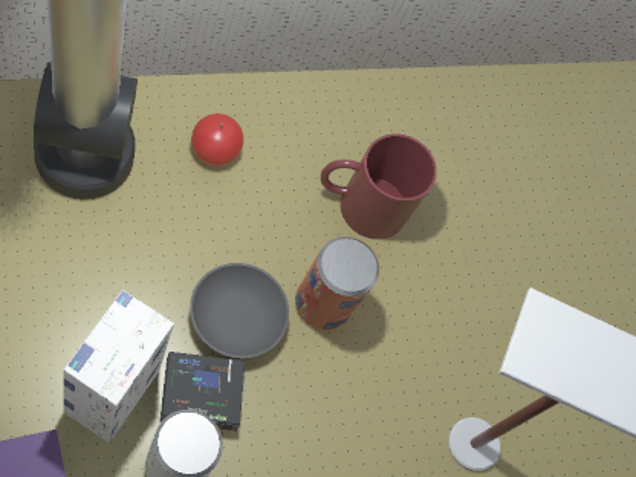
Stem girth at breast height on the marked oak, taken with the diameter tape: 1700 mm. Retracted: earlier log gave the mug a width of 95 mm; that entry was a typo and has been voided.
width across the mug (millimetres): 122
